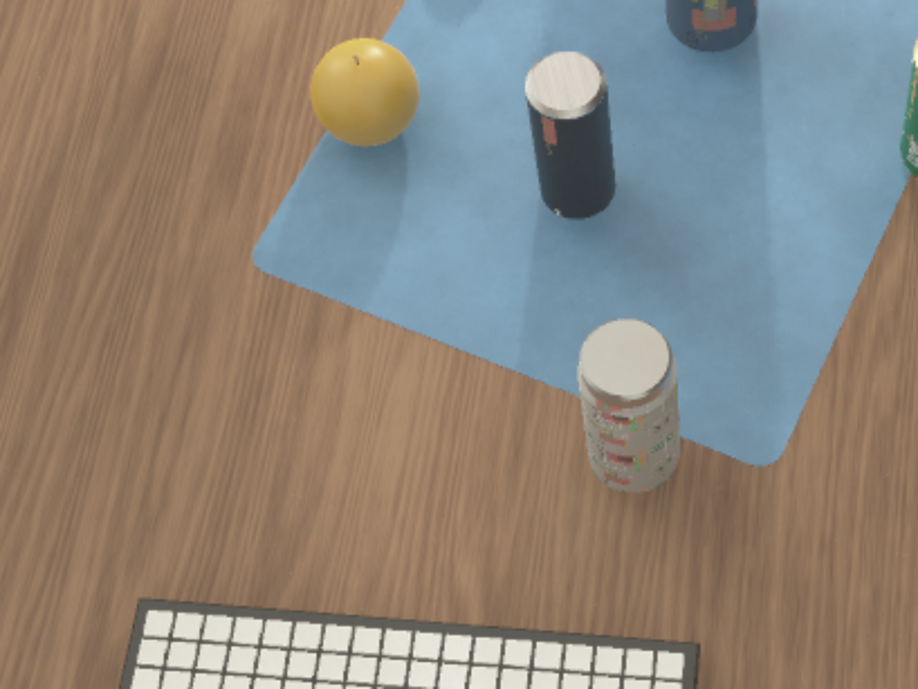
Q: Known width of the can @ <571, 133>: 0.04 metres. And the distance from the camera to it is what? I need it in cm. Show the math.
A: True size = 4.0 cm (given)
Edge pixels: (532, 139), (608, 132)
Size in pixels = sqrt((608 - 532)^2 + (139 - 132)^2) = 76 px
Focal length ≈ 2020 px
Distance from the camera = focal length * true size / size in pixels = 2020 * 4.0 / 76 = 106.3 cm
